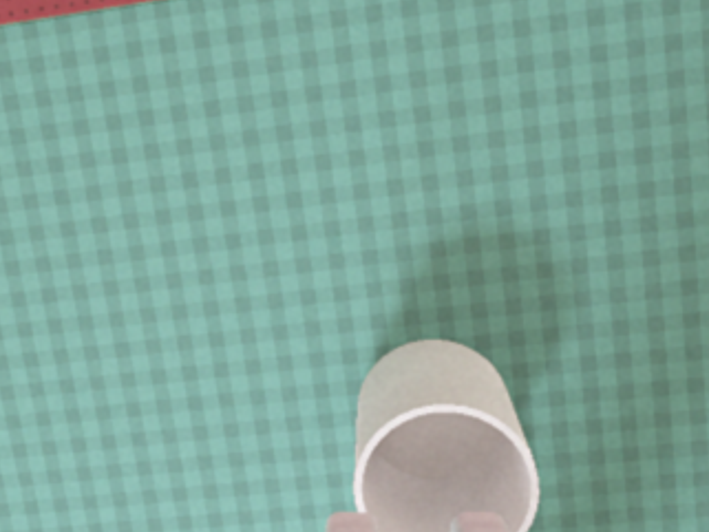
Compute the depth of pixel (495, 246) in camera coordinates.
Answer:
496 mm
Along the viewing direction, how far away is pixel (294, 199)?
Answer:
492 mm
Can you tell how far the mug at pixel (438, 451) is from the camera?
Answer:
520 mm
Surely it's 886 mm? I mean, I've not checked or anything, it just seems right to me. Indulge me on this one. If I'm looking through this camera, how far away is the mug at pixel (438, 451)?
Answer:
520 mm
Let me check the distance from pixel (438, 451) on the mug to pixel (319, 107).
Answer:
196 mm
